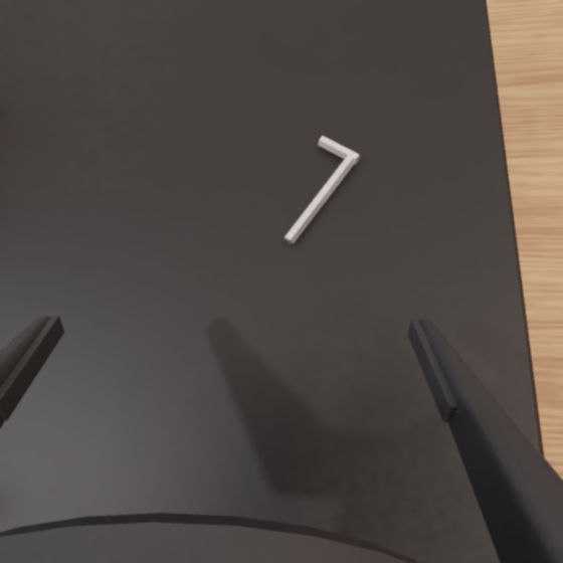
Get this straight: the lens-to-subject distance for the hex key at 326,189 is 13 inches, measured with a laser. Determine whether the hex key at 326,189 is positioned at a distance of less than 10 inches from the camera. No
